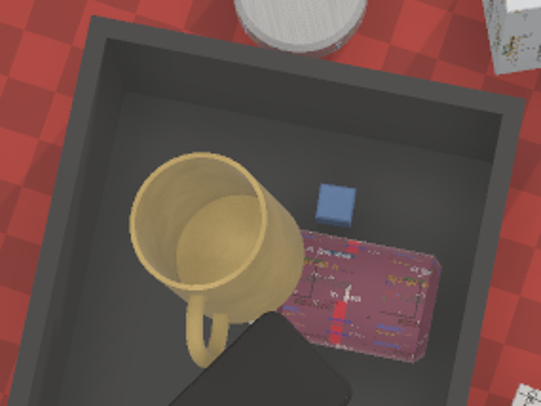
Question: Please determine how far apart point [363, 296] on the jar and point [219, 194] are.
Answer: 0.11 m

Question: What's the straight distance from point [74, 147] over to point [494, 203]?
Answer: 0.25 m

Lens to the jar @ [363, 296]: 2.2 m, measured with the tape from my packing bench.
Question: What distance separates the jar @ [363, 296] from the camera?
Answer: 2.2 m

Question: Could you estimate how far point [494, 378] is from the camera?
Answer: 2.26 m

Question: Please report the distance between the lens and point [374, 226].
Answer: 2.27 m

